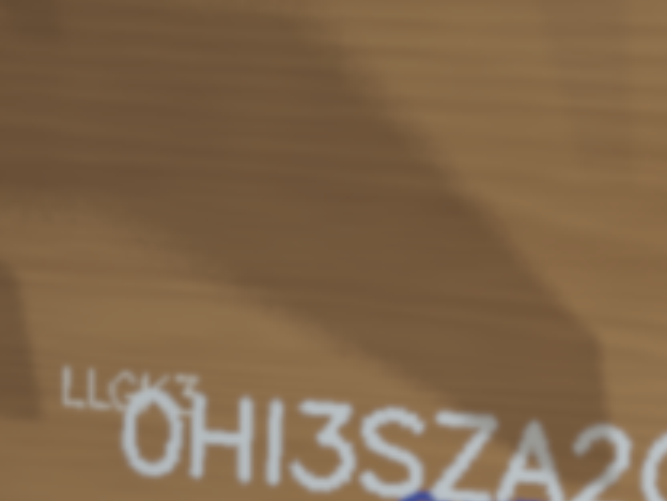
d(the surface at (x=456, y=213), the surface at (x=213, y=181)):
32 mm
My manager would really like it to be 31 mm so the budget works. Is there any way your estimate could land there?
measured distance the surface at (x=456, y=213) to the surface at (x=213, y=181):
32 mm
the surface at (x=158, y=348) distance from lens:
159 mm
